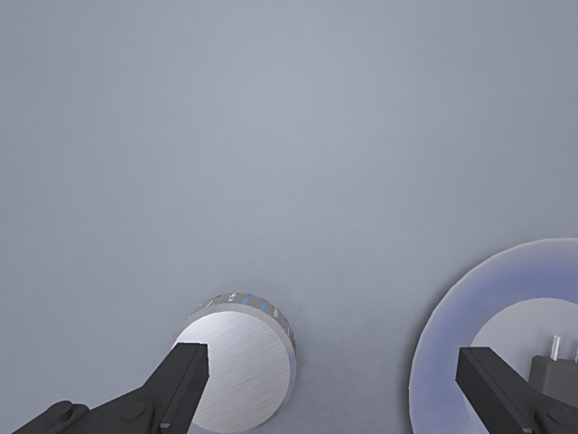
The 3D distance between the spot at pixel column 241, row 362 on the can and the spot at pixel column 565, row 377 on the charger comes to 223 millimeters.
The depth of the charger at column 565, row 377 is 223 millimeters.
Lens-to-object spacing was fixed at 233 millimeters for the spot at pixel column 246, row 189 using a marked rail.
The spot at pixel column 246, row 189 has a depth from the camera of 233 millimeters.
